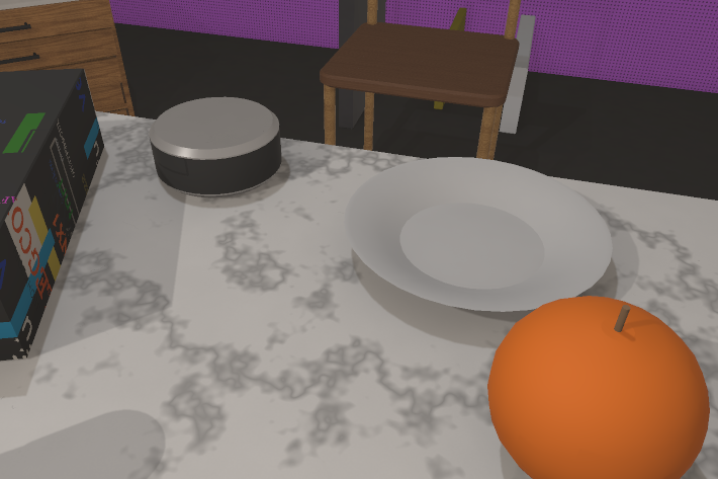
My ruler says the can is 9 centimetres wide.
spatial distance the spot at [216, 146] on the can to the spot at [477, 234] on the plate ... 19 centimetres
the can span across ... 9 centimetres
